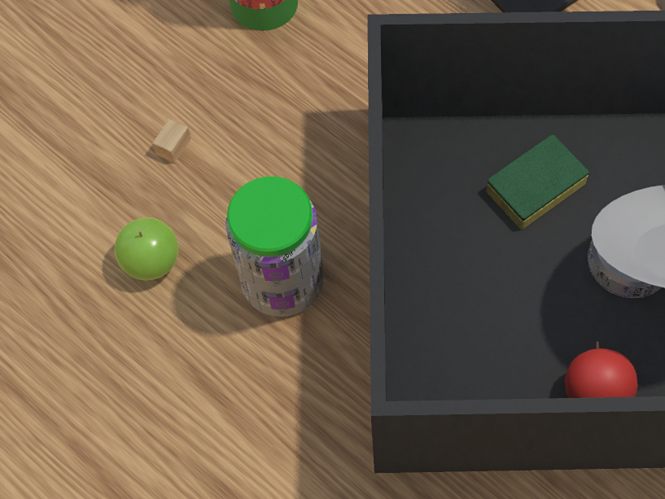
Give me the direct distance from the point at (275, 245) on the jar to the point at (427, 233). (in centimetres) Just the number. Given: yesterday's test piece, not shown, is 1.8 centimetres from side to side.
21.9
